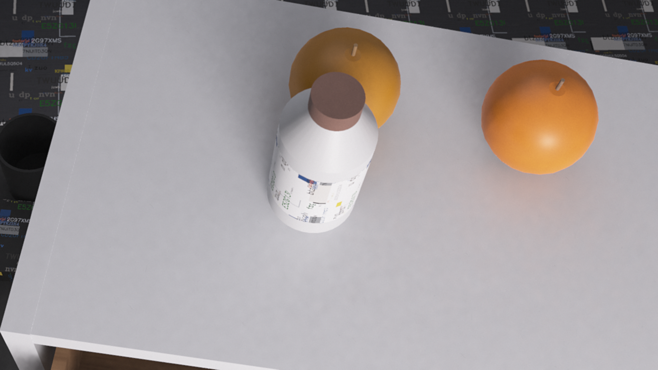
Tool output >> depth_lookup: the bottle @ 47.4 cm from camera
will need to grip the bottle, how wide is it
4.9 cm
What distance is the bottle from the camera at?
47.4 cm
